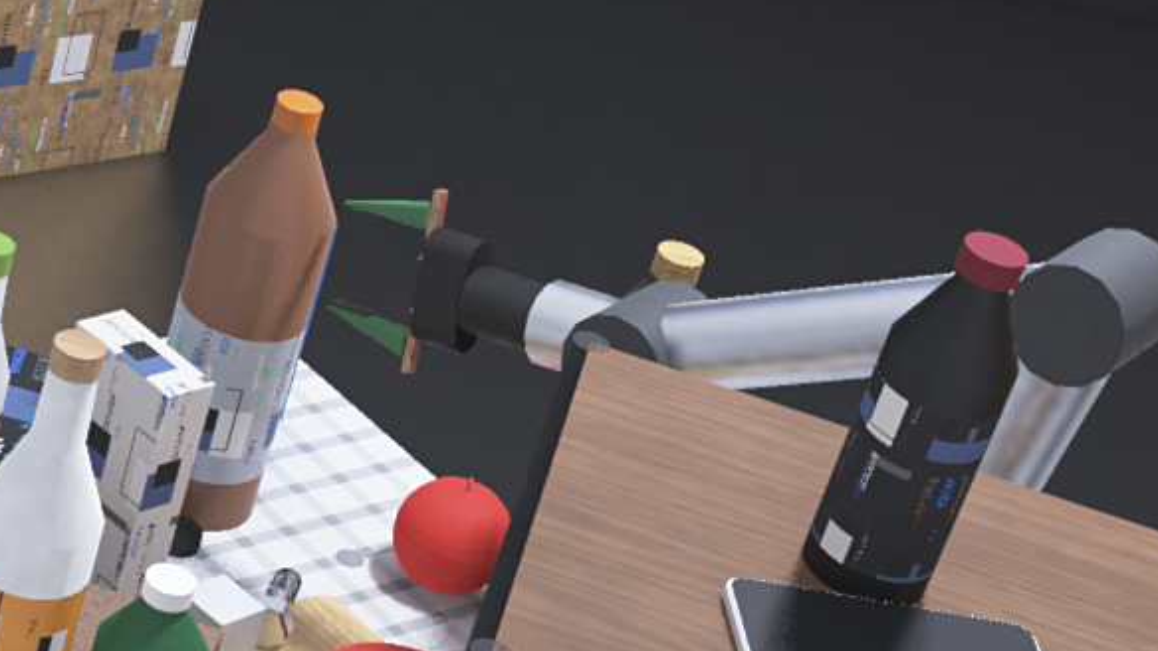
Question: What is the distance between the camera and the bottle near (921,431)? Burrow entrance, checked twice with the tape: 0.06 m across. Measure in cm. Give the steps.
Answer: True span ≈ 18.4 cm
Opposite edges: (854, 597), (1000, 236)
Apparent span = √((1000 − 854)² + (597 − 236)²) = 389 px
Focal length ≈ 3450 px
Distance from the camera = focal length × true span / apparent span = 3450 × 18.4 / 389 = 163.2 cm
